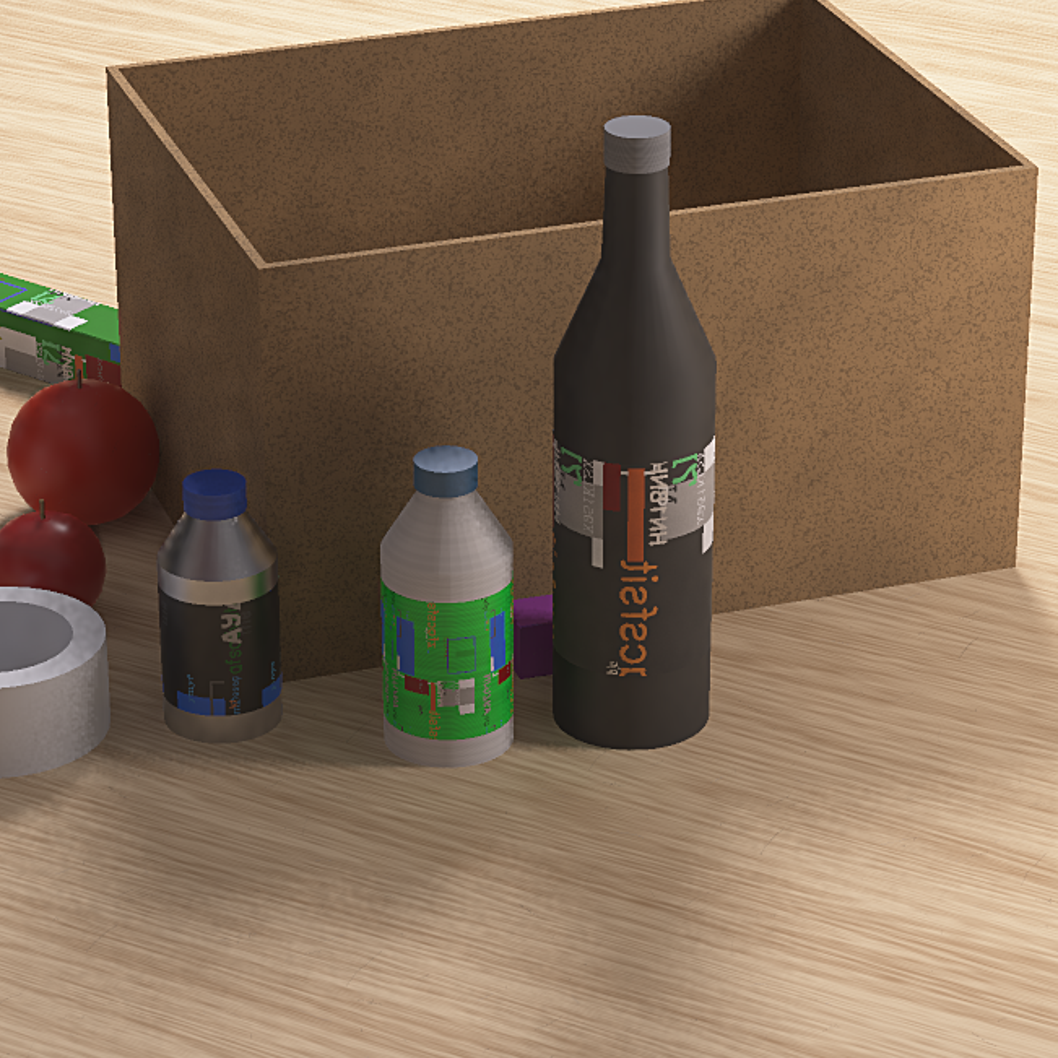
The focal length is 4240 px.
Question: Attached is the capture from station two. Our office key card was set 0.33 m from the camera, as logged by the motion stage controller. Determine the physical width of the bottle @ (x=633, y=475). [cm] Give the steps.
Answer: Depth: about 197.3 cm
Opposite edges: (553, 433), (714, 433)
Span in pixels = 714 - 553 = 161 px
Real span = depth * span in pixels / focal length = 197.3 * 161 / 4240 = 7.5 cm
